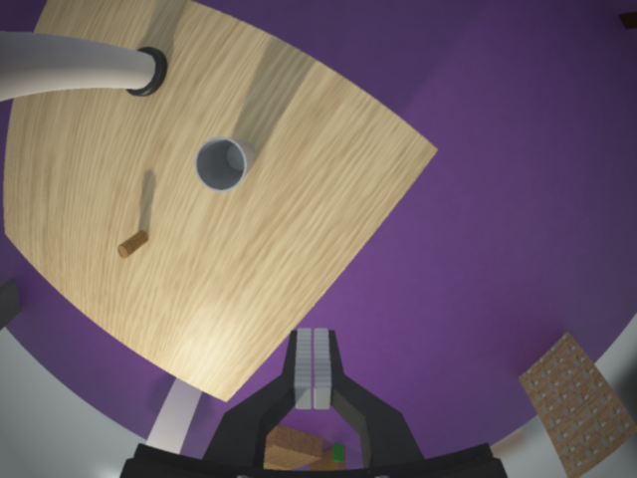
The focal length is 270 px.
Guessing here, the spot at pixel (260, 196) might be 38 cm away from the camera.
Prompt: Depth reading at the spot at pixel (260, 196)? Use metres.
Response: 0.434

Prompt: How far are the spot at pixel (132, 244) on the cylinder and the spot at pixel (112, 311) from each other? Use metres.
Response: 0.311

